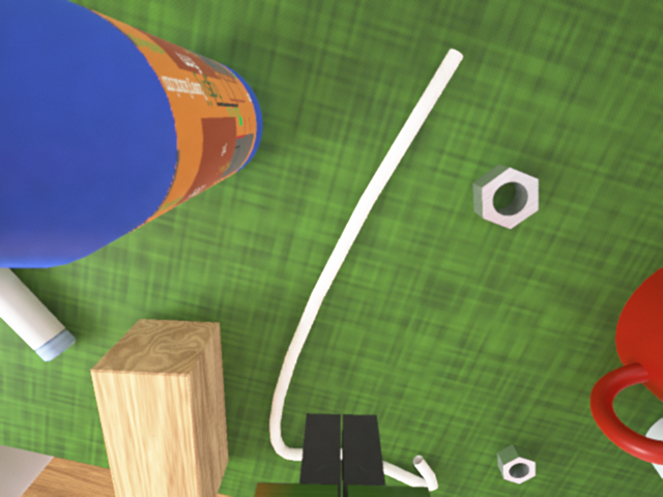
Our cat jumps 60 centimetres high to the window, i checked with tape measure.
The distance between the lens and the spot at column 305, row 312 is 21.4 centimetres.
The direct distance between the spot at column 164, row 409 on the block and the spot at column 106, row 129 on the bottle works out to 15.8 centimetres.
